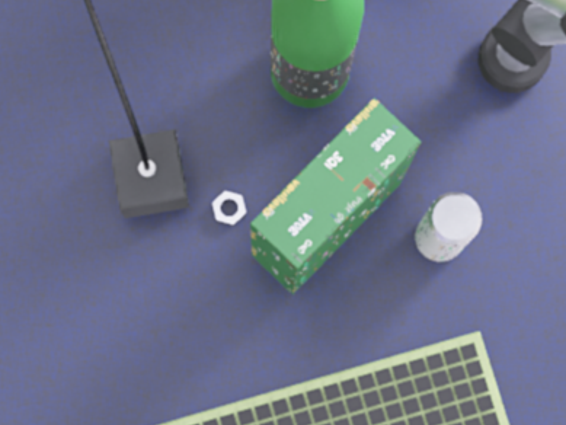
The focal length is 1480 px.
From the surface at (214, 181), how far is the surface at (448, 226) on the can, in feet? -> 0.9 feet
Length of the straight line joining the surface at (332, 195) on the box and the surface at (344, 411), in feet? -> 0.9 feet
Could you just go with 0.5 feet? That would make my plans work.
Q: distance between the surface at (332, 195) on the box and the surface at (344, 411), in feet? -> 0.9 feet
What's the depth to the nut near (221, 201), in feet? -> 5.2 feet
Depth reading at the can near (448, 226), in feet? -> 4.8 feet
